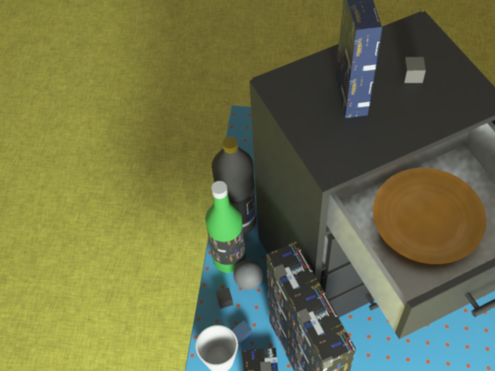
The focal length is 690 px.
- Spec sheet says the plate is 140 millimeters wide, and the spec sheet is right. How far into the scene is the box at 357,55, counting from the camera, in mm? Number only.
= 760
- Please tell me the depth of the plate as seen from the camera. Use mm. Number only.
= 885
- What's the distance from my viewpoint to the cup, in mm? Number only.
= 1137
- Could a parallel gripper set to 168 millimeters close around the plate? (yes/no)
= Yes.
